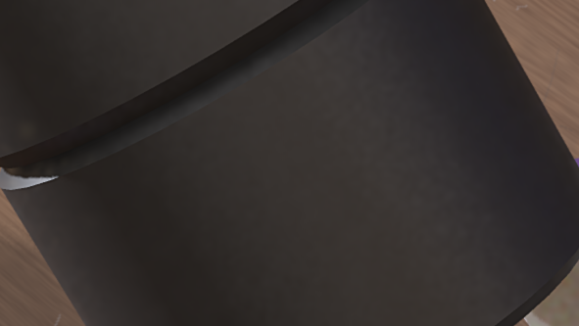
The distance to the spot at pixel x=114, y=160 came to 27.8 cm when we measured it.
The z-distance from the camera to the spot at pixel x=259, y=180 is 27.6 cm.
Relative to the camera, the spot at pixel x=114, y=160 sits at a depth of 27.8 cm.
